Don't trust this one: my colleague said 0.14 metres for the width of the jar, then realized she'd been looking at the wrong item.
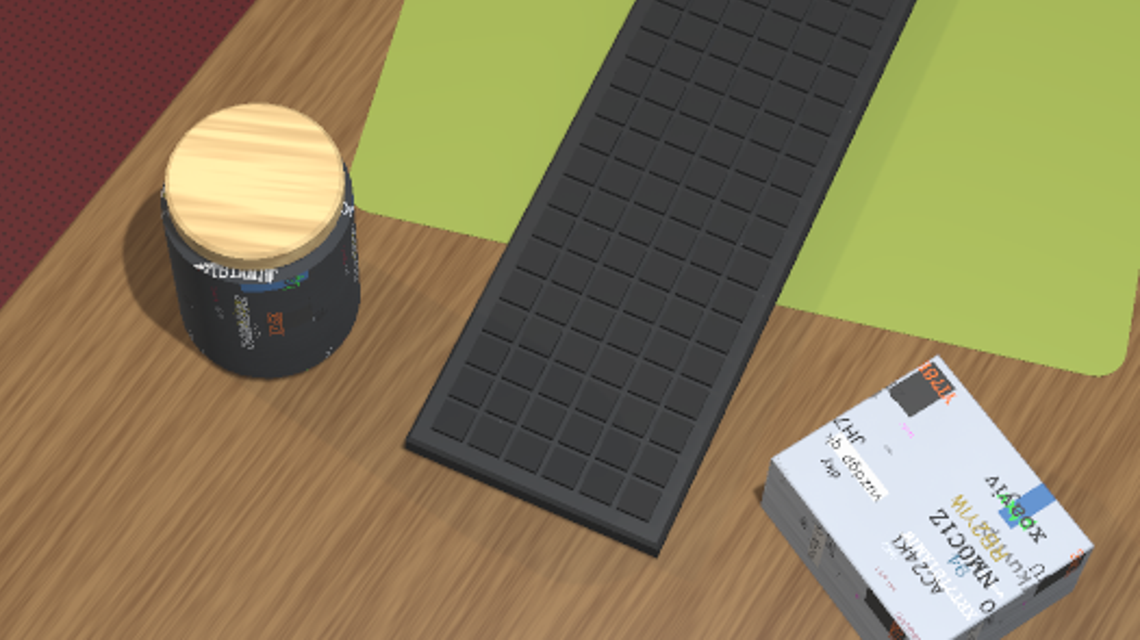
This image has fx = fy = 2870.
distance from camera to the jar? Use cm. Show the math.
Actual span: about 8.5 cm
Edge pixels: (171, 255), (355, 225)
Apparent span = sqrt((355 - 171)^2 + (255 - 225)^2) = 186 px
Depth = focal length * actual span / apparent span = 2870 * 8.5 / 186 = 131.2 cm
